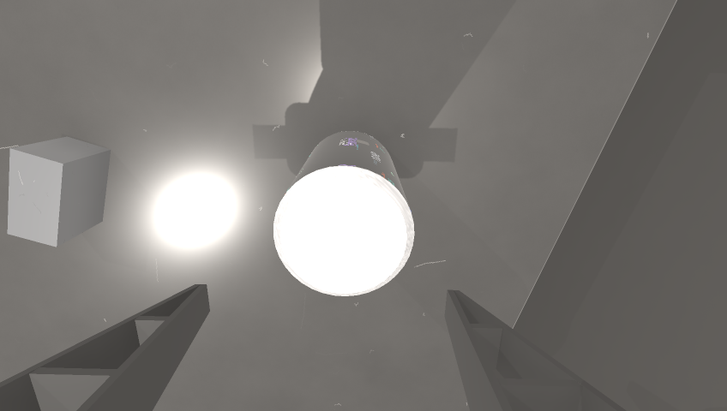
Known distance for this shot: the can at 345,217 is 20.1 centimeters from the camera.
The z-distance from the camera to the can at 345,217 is 20.1 centimeters.
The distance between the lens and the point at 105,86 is 31.5 centimeters.
